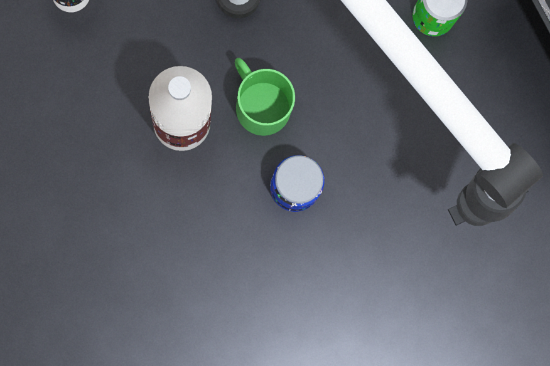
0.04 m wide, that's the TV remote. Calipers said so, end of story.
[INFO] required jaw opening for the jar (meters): 0.07
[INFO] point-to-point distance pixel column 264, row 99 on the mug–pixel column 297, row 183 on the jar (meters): 0.18
